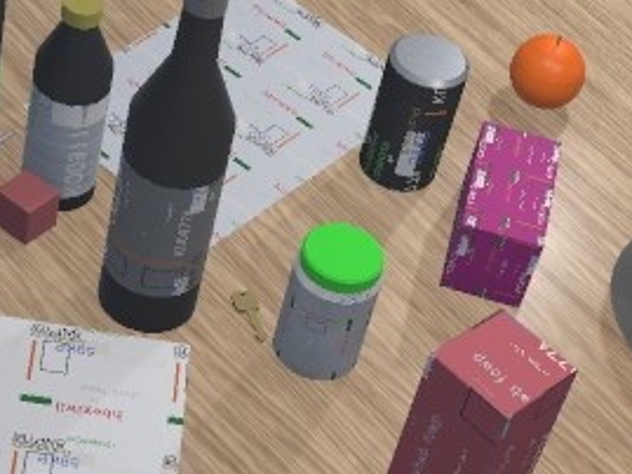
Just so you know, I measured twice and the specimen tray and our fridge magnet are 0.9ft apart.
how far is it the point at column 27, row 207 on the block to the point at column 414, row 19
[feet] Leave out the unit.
1.6

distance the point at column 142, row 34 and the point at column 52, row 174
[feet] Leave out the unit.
0.8

